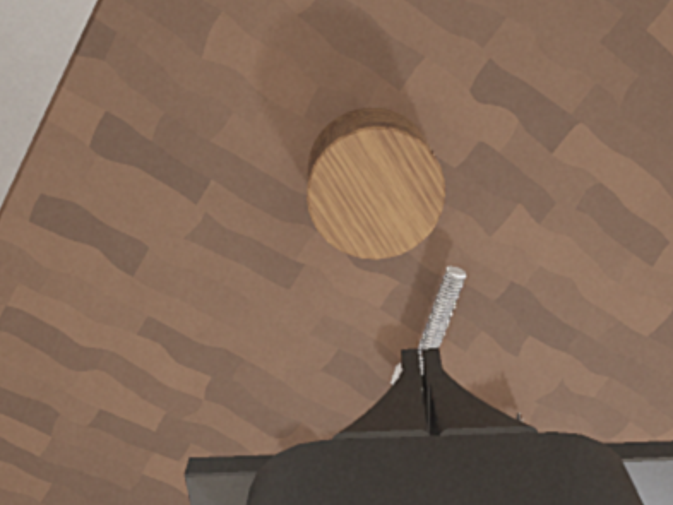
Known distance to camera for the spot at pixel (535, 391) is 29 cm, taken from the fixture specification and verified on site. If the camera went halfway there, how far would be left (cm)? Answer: 14.5 cm
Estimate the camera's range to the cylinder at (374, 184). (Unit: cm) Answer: 22.4 cm
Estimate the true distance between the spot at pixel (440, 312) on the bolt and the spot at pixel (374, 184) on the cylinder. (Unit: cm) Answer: 6.2 cm
